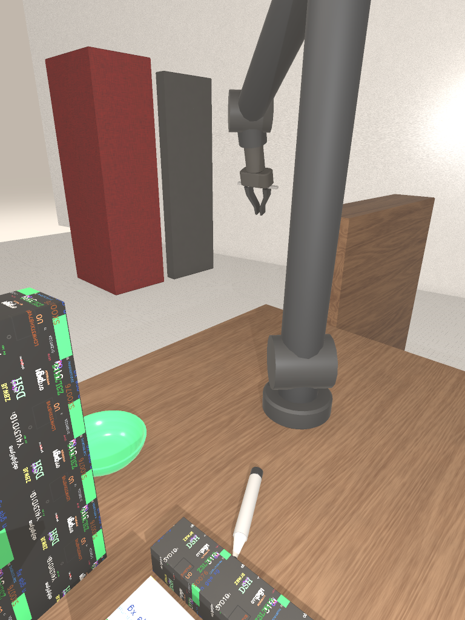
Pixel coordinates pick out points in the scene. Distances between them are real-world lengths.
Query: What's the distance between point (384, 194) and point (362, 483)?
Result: Approximately 114 inches.
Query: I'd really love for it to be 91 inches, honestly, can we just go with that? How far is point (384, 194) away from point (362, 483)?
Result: Around 114 inches.
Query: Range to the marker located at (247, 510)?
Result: It's roughly 18 inches from the lens.
